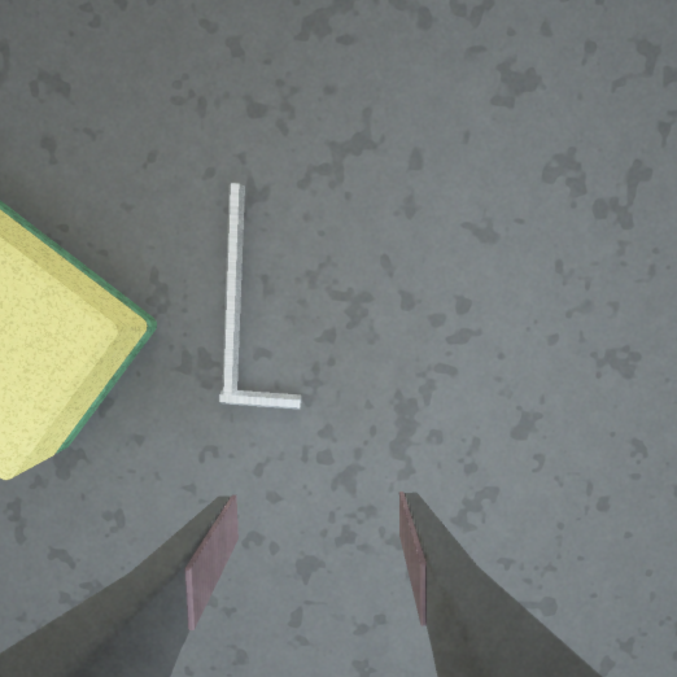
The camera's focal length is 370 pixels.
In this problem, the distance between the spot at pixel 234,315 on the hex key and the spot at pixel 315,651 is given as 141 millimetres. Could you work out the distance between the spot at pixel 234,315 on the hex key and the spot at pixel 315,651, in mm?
141
